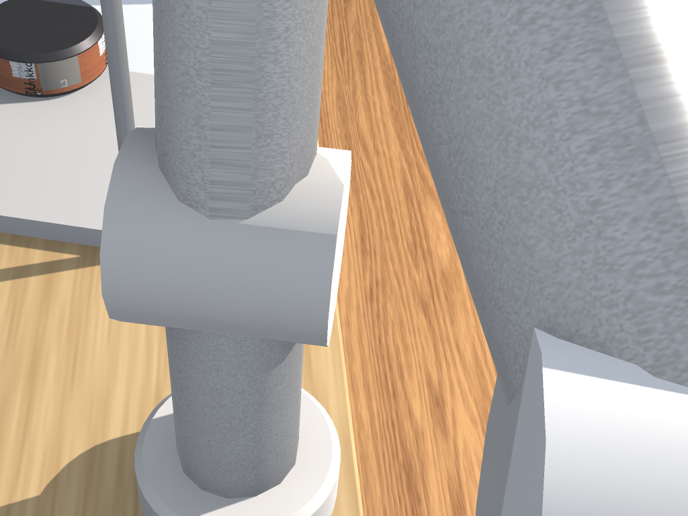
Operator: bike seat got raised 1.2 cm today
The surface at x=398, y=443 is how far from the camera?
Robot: The surface at x=398, y=443 sits about 133 cm away.
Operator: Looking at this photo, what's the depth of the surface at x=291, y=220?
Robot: 33.6 cm or so.
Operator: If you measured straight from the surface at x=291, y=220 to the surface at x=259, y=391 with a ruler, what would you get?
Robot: They're about 9 cm apart.
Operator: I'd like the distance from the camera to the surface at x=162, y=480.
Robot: I'd estimate 45.1 cm.
